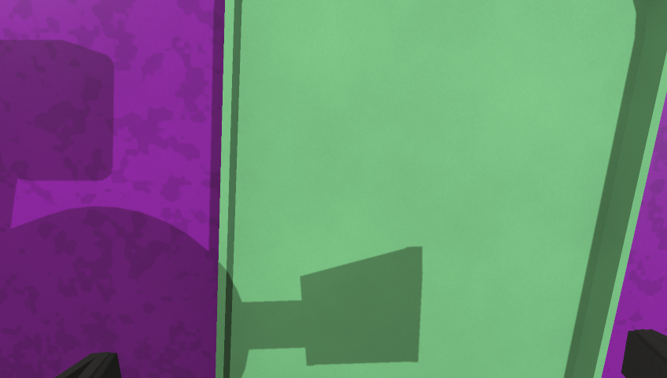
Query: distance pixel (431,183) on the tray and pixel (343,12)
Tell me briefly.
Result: Around 70 mm.
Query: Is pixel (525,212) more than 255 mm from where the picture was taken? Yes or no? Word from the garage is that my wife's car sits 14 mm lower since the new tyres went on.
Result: no
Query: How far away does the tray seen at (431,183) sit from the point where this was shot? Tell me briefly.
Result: 182 mm from the camera.
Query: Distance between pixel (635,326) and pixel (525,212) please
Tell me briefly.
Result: It comes to 72 mm.
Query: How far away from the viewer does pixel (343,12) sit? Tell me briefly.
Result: Its depth is about 168 mm.
